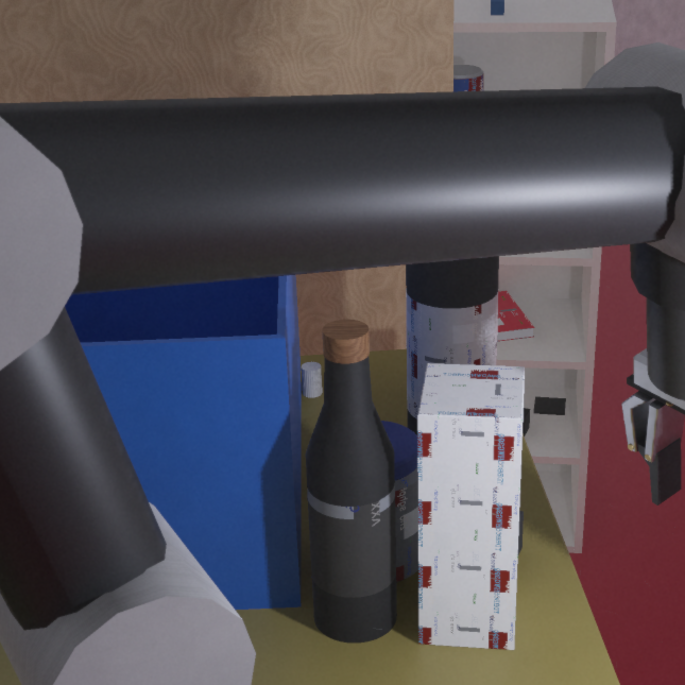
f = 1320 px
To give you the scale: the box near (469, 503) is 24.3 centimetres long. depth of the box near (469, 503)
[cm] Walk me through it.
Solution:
Physical size = 24.3 cm (from the question)
Edge pixels: (461, 645), (472, 365)
Size in the image = sqrt((472 - 461)**2 + (645 - 365)**2) = 280 px
Depth = focal length * physical size / size in the image = 1320 * 24.3 / 280 = 114.6 cm
